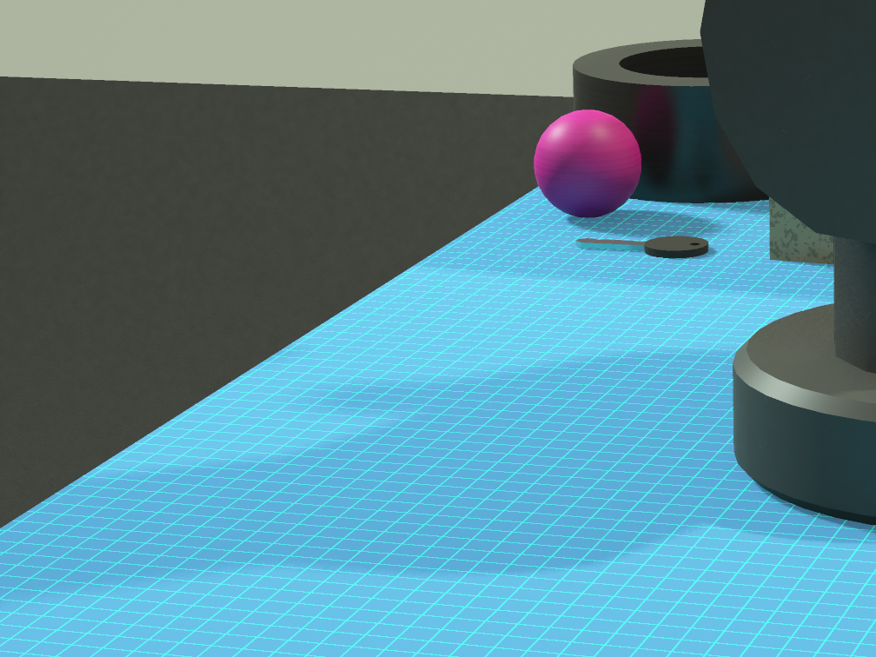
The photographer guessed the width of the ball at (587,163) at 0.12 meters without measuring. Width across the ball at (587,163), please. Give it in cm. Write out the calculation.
Depth ≈ 123.7 cm
Opposite edges: (549, 201), (625, 125)
Span in the image = √((625 - 549)² + (201 - 125)²) = 107 px
Focal length ≈ 3140 px
Actual span = depth · span in the image / focal length = 123.7 · 107 / 3140 = 4.2 cm
